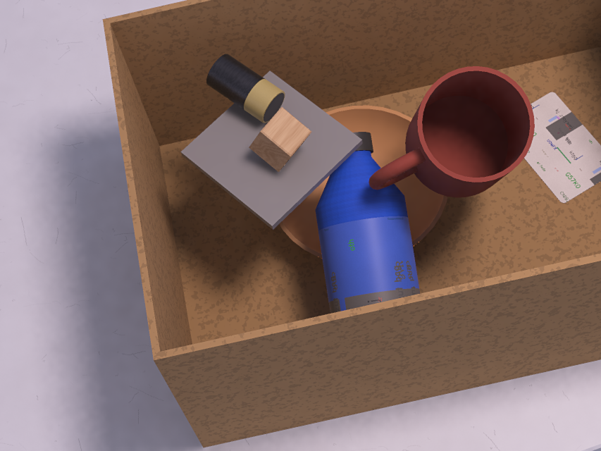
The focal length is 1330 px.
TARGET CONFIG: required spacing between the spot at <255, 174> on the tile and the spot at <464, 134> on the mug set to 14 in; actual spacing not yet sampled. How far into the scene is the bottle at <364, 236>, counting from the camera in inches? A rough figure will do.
35 in
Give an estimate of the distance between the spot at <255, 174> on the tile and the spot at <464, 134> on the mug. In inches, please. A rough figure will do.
6 in
